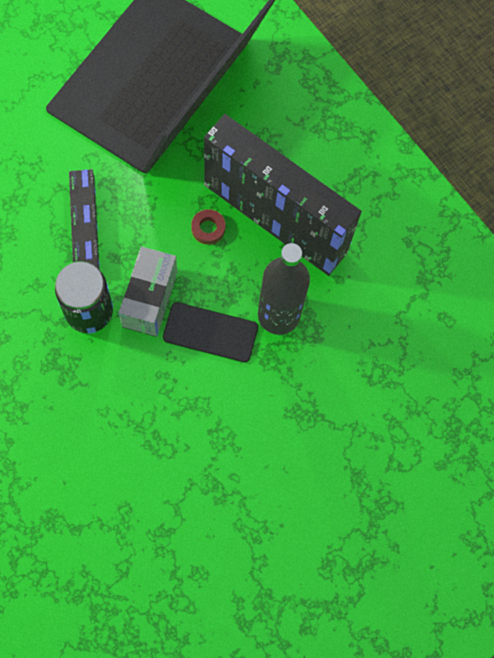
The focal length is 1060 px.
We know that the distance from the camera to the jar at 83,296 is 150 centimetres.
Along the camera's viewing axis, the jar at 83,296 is 150 centimetres out.
